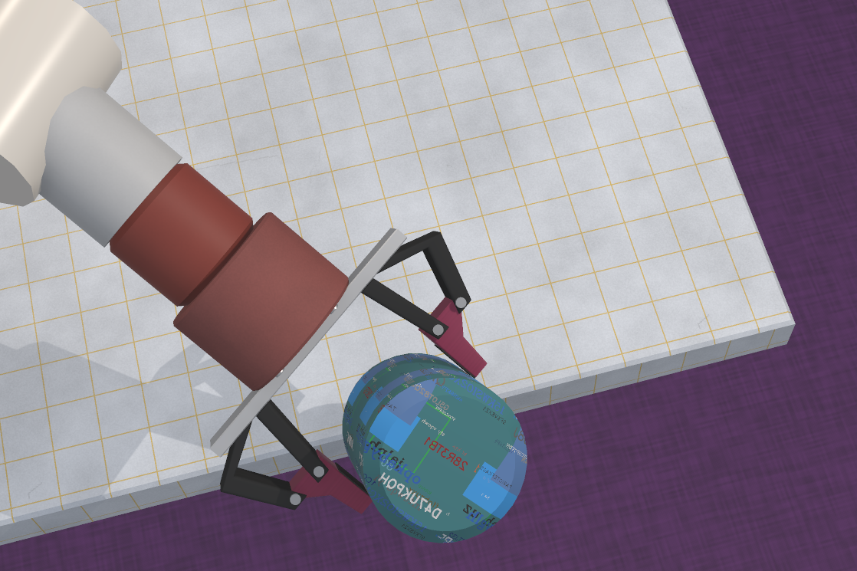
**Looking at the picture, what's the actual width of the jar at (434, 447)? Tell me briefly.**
0.065 metres or so.

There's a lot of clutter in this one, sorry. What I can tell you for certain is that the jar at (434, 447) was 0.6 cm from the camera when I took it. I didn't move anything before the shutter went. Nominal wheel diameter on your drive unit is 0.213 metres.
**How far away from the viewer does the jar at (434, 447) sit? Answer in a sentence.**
About 0.602 metres, going by the photo. Is 0.6 cm a typo?

